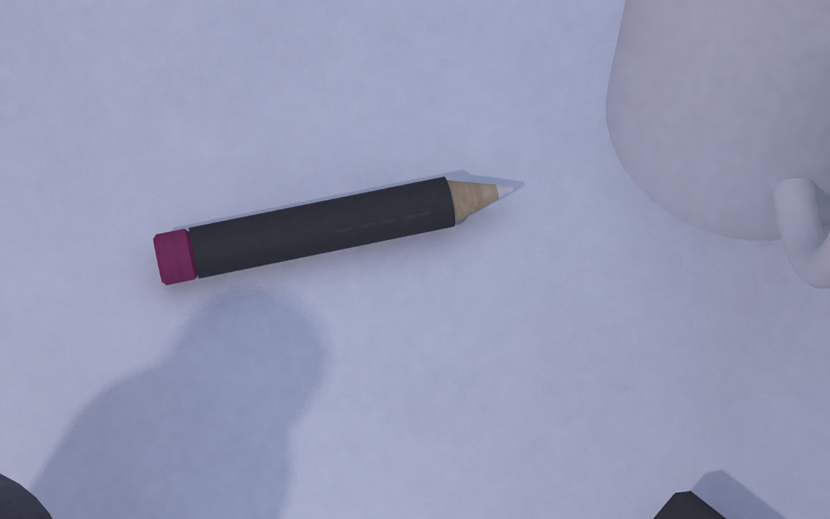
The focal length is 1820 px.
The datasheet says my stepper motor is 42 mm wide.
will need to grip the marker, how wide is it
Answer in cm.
1.3cm

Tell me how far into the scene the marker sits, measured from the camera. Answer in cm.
45cm

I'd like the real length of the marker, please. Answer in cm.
9.1cm

